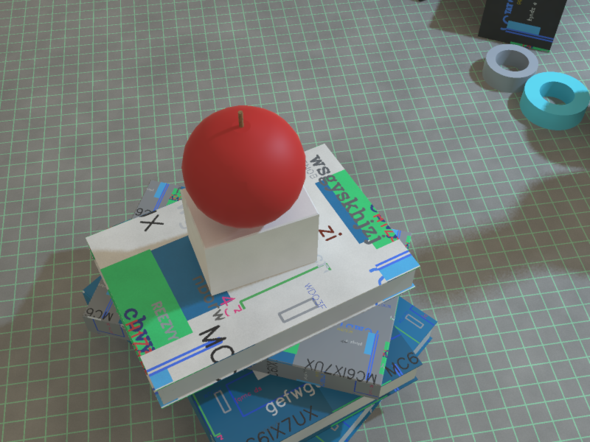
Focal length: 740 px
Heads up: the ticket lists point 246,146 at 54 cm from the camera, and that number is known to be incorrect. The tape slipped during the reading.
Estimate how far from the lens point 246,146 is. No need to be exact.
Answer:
About 39 cm.
